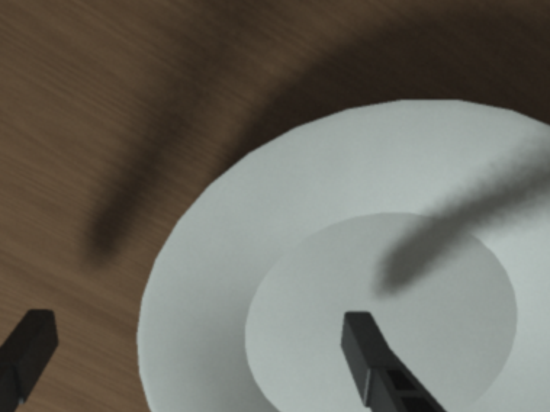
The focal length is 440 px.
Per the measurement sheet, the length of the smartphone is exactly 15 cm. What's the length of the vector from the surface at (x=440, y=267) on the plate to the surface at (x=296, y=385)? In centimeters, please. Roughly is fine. ~7 cm
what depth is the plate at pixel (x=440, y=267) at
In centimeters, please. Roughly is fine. ~17 cm
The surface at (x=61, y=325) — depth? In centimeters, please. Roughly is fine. ~17 cm
